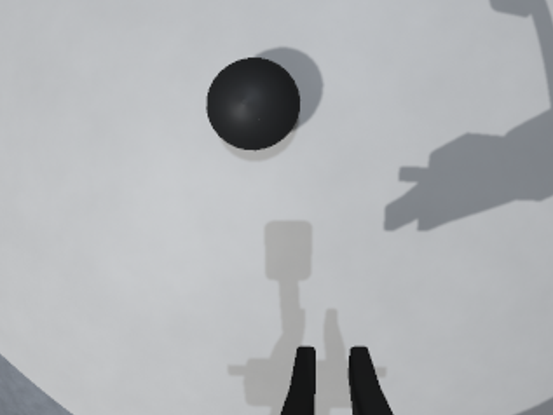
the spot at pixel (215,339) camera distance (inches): 14
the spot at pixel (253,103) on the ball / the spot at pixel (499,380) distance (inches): 14.6
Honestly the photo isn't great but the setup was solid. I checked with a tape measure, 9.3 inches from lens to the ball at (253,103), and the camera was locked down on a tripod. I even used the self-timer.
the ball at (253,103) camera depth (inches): 9.3
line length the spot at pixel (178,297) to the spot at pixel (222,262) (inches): 2.3
